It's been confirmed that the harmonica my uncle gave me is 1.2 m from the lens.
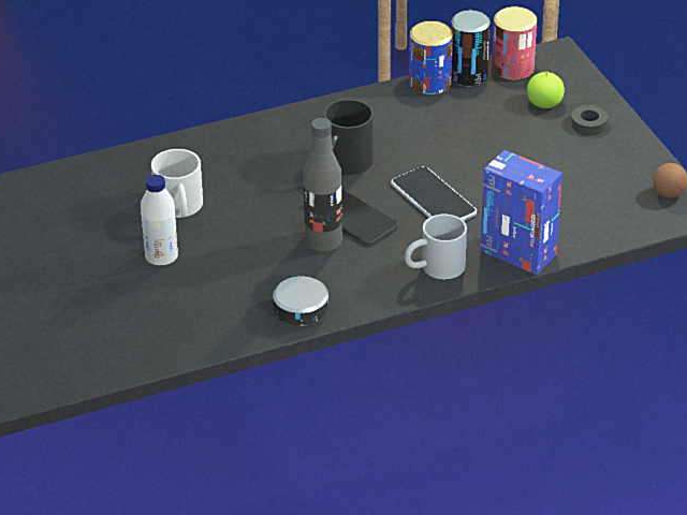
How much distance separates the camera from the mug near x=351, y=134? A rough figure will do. 3.5 m
